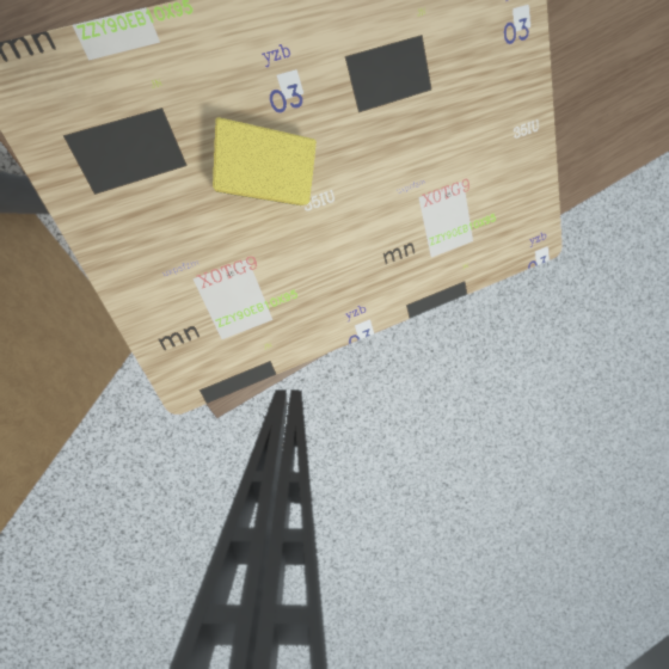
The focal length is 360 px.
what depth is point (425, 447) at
1658 millimetres.
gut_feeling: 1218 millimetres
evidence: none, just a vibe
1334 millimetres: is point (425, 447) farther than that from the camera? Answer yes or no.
Yes.
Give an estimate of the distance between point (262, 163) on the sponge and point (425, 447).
1573 millimetres.
